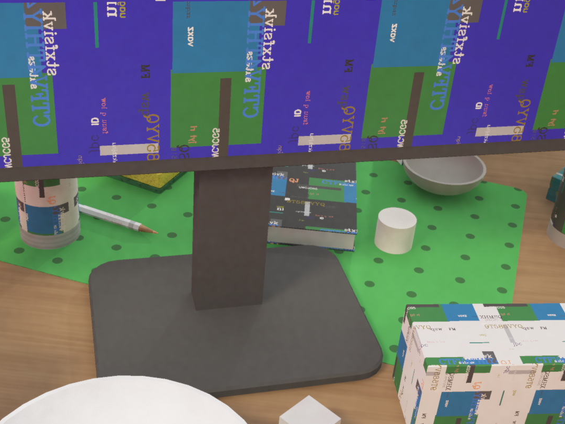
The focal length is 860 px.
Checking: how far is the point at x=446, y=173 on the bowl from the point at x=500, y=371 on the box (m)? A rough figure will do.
0.38m.
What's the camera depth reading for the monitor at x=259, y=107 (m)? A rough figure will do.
0.6m.
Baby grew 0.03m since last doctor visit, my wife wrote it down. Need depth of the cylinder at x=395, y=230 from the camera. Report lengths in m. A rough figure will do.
0.79m.
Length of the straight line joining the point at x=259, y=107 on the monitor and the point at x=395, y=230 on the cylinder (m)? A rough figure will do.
0.24m.
